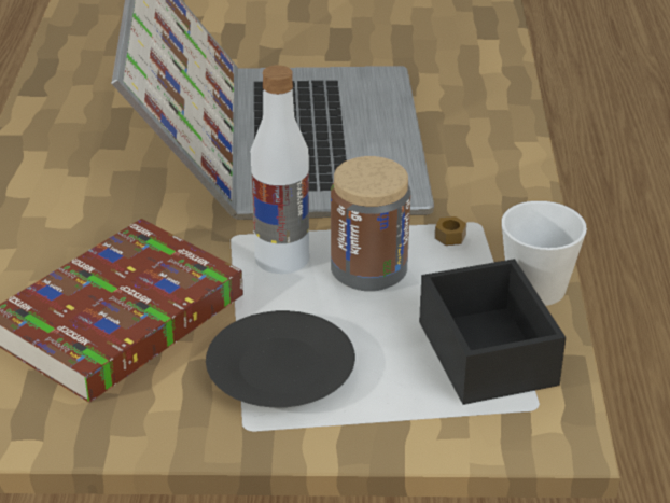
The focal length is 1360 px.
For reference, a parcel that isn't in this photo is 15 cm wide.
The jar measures 8 cm across.
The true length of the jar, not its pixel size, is 14 cm.
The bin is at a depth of 142 cm.
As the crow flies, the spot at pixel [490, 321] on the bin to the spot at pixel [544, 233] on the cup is 12 cm.
